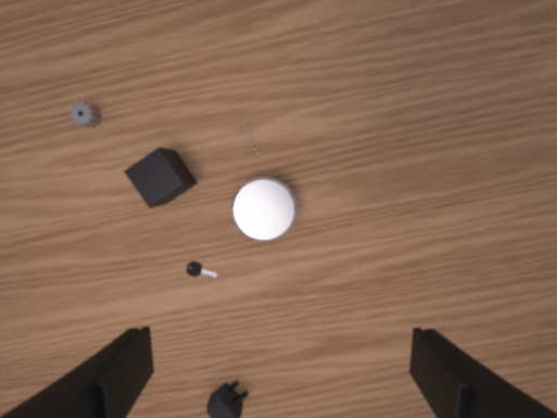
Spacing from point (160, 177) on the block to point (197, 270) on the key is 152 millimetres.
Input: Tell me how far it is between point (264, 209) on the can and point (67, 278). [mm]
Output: 330 mm
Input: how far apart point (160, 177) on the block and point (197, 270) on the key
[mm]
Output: 152 mm
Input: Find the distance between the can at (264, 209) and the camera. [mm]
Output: 356 mm
